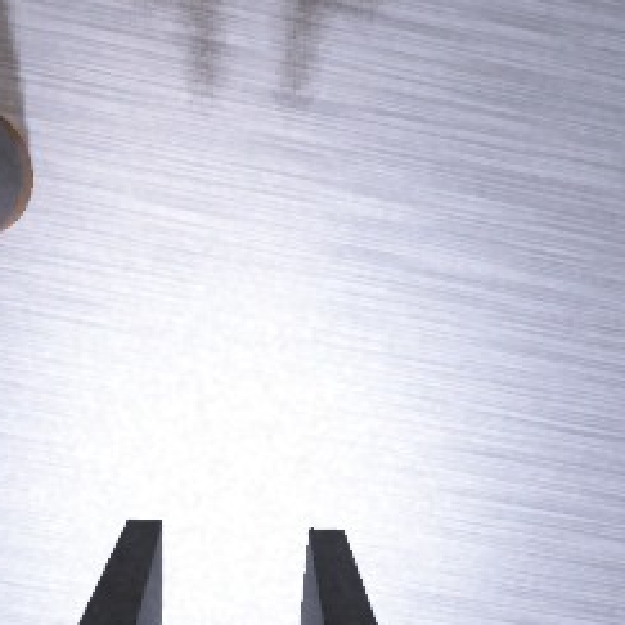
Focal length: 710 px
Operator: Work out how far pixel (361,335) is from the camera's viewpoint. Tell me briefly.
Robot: 11.3in.
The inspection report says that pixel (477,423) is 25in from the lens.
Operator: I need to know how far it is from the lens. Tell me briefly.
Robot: That's 25in.
